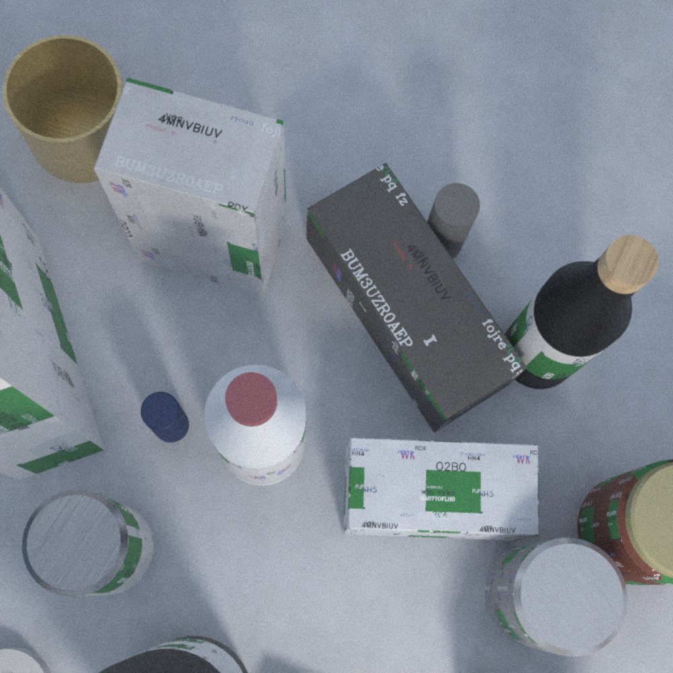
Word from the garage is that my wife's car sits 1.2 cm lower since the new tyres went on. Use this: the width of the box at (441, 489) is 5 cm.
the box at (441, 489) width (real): 5 cm.
